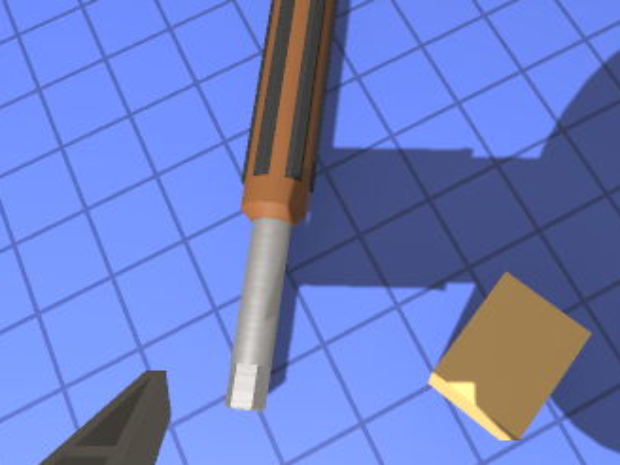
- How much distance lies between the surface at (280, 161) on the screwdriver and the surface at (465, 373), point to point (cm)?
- Approx. 6.9 centimetres
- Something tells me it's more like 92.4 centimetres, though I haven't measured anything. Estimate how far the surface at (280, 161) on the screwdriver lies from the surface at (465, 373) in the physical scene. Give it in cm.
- Approx. 6.9 centimetres
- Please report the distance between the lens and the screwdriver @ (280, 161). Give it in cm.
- Approx. 18.2 centimetres
